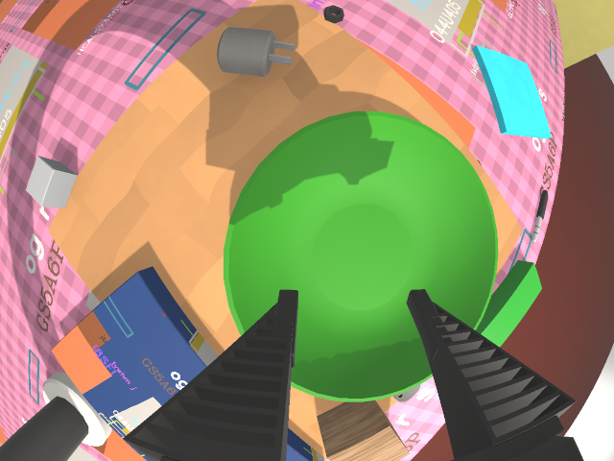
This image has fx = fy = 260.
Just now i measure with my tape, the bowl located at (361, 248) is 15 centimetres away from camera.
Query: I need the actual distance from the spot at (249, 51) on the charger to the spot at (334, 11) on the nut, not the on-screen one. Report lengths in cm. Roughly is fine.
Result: Straight line: 9 centimetres.
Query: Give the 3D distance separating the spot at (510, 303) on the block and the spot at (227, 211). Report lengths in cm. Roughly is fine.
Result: It comes to 21 centimetres.
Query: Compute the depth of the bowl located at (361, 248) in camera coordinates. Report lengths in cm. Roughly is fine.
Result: I'll go with the given 15 centimetres.
